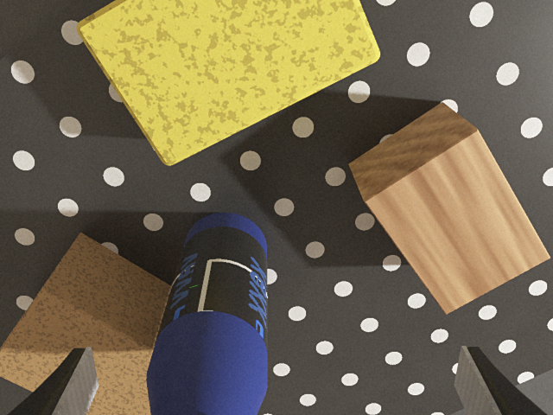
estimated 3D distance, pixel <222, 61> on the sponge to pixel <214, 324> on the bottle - 9.5 centimeters
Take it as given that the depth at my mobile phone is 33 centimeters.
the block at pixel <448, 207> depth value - 20.3 centimeters
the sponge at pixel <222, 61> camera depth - 18.5 centimeters
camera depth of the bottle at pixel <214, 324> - 17.2 centimeters
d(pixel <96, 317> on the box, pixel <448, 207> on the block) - 15.5 centimeters
